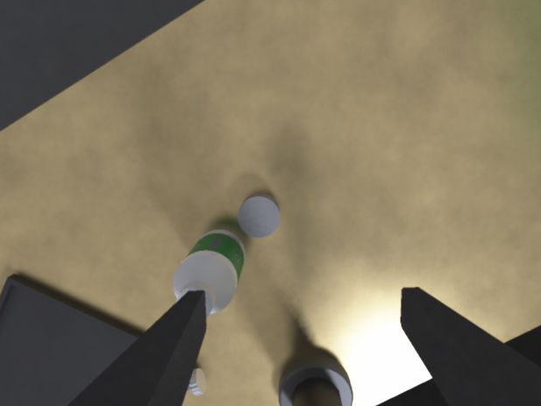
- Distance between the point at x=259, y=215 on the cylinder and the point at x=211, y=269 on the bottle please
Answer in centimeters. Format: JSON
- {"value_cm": 9.1}
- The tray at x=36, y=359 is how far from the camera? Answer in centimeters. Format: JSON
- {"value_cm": 46.3}
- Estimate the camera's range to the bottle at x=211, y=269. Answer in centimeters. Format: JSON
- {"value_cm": 33.1}
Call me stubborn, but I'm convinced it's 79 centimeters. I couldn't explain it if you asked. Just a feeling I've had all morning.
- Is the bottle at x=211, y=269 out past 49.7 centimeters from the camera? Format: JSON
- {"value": false}
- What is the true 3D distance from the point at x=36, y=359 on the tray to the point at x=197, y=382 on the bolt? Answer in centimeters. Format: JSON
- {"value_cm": 20.3}
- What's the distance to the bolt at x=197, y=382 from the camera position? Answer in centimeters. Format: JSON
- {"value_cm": 43.8}
